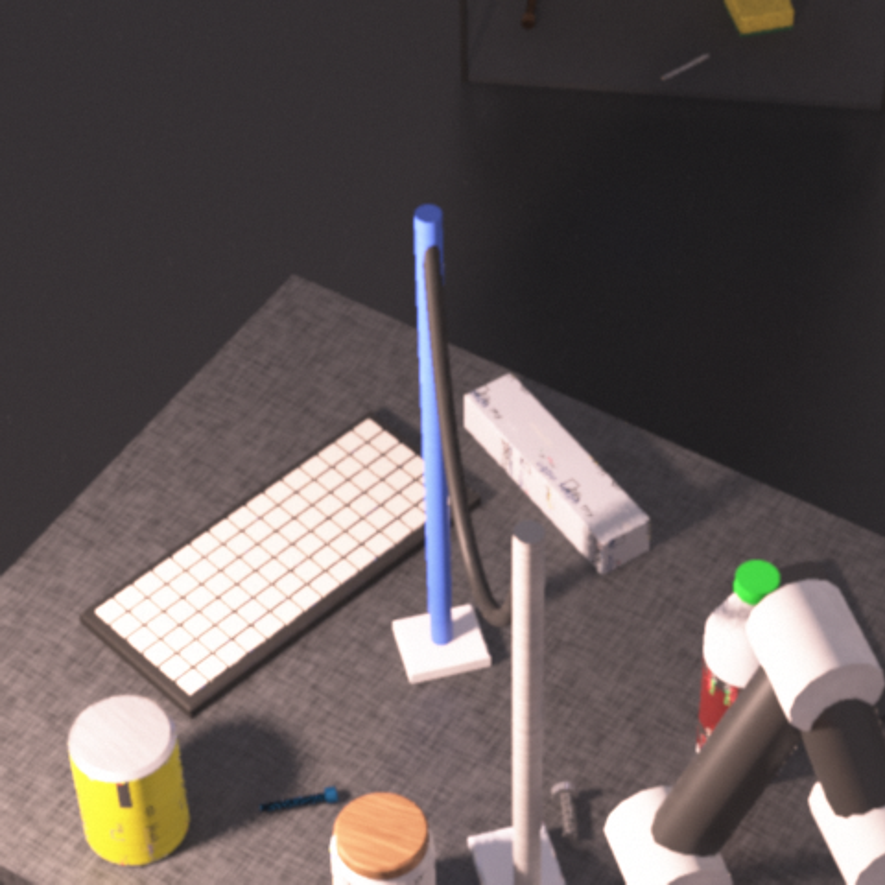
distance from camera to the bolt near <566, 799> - 205 centimetres.
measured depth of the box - 223 centimetres.
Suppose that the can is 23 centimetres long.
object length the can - 23 centimetres.
